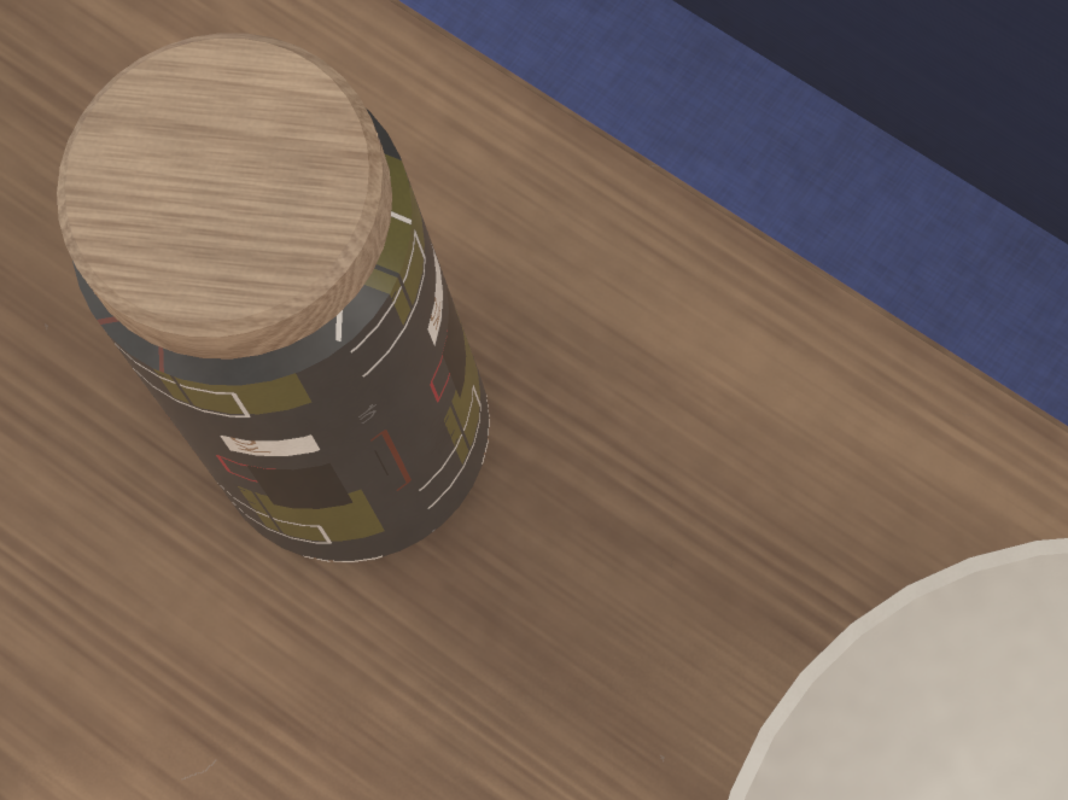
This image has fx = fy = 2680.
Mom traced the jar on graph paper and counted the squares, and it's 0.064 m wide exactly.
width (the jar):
0.064 m
